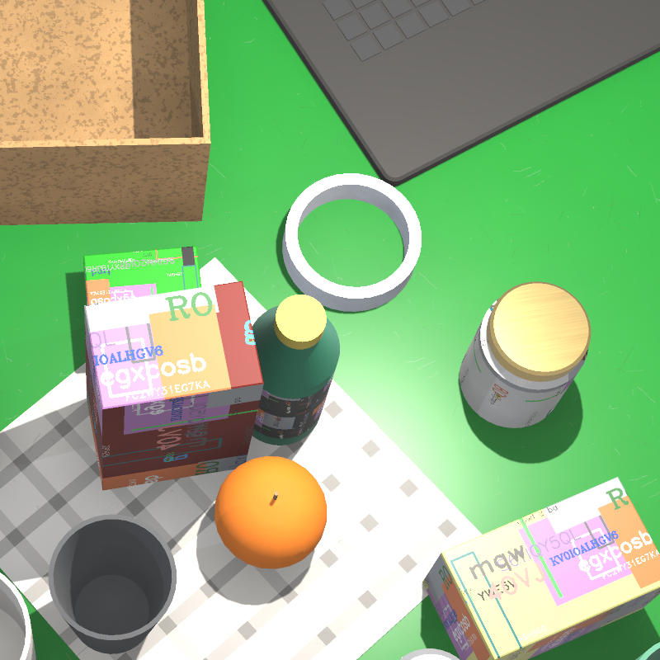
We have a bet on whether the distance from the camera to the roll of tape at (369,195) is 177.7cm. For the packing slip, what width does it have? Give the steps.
Distance from the camera ≈ 131.7 cm
Endpoints: (285, 228), (418, 256)
Size in pixels = √((418 - 285)² + (256 - 228)²) = 136 px
Focal length ≈ 1950 px
Physical size = distance from the camera · size in pixels / focal length = 131.7 · 136 / 1950 = 9.2 cm
